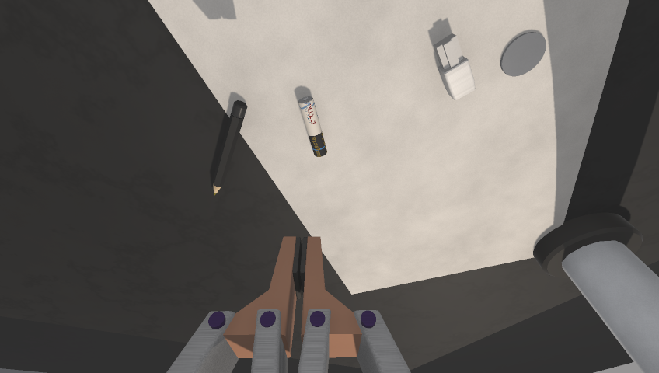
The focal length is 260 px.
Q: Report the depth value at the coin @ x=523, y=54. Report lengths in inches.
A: 6.3 in.
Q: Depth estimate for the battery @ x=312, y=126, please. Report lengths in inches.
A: 7.1 in.
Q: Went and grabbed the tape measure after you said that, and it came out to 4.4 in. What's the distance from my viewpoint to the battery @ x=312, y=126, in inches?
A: 4.4 in.
